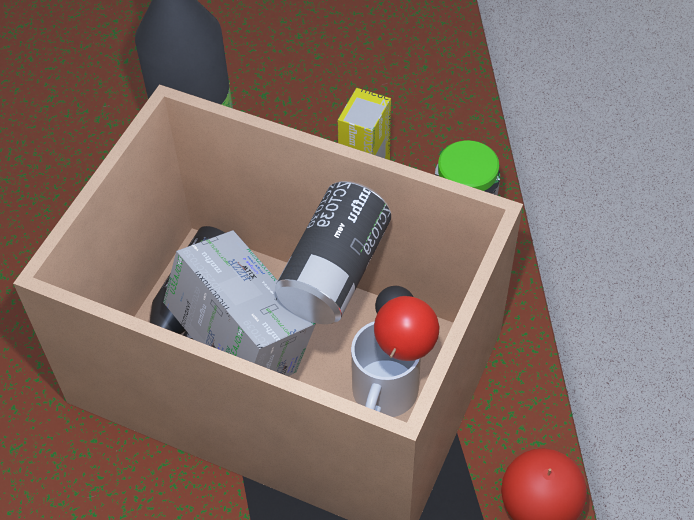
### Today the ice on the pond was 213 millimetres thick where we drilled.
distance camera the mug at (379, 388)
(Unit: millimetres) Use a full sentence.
Relative to the camera, the mug at (379, 388) sits at a depth of 1118 millimetres.

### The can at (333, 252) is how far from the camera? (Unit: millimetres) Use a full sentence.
The can at (333, 252) is at a depth of 1028 millimetres.

